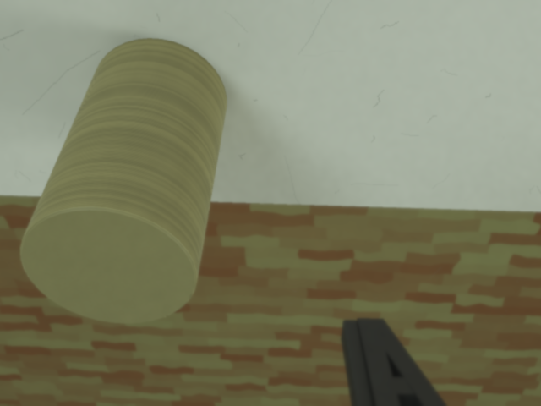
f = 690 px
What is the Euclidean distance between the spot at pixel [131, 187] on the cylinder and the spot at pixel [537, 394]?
approximately 1.635 meters
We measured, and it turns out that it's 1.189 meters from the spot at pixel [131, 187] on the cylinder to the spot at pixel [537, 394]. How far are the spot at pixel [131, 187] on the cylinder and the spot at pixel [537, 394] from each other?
1.189 meters
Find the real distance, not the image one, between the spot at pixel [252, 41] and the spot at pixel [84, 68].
approximately 0.048 meters
